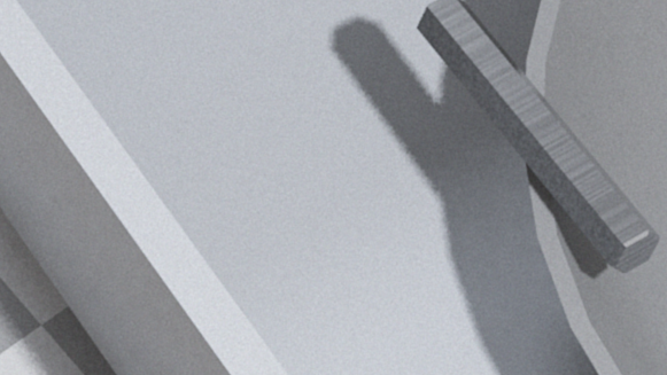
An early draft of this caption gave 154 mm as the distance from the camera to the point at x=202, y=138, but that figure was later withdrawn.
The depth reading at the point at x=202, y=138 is 554 mm.
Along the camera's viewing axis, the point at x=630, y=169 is 525 mm out.
